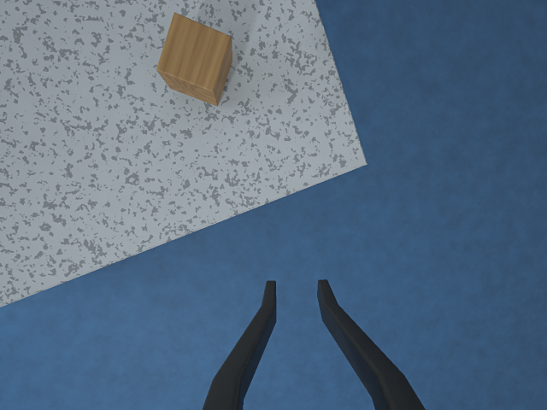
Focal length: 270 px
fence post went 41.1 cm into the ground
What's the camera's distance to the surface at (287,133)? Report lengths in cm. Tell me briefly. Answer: About 24.8 cm.
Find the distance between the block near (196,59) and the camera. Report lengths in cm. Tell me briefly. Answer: About 19.3 cm.
